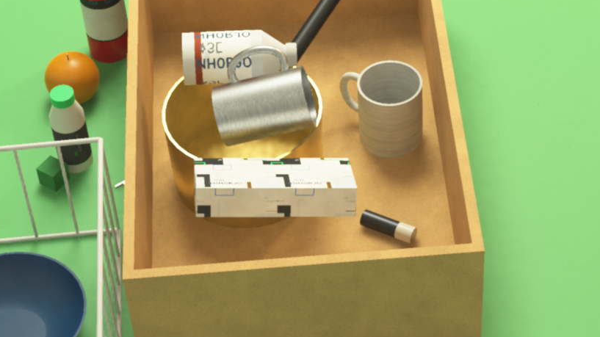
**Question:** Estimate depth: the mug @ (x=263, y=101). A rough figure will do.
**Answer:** ~2 meters

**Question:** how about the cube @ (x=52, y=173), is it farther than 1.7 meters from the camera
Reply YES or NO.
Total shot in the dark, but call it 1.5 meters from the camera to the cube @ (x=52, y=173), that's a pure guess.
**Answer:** YES

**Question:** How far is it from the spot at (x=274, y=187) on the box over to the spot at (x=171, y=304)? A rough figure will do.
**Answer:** ~0.2 meters

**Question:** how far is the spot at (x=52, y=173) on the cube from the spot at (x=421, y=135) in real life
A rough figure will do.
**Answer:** ~0.5 meters

